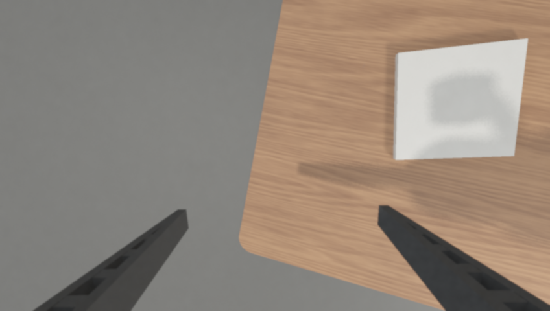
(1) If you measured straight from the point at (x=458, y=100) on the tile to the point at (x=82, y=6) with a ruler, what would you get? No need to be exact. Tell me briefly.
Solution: Around 37 centimetres, point to point.
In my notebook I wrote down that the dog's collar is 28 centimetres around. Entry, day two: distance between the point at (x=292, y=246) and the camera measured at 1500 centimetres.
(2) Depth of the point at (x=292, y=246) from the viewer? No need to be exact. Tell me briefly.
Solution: 1500 centimetres can't be right. It looks like about 23 centimetres.
